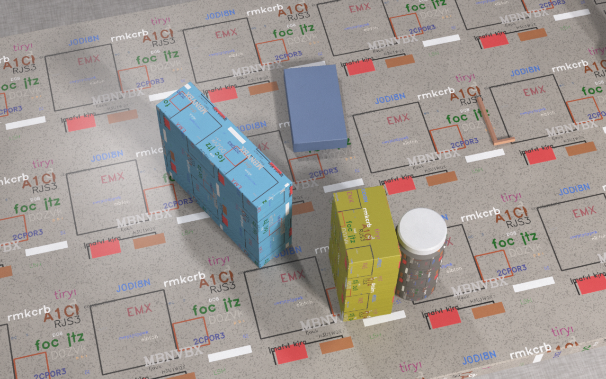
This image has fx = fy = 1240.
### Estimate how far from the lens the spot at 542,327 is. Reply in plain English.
Close to 1.62 m.

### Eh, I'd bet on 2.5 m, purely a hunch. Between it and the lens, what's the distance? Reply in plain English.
The depth is 1.62 m.

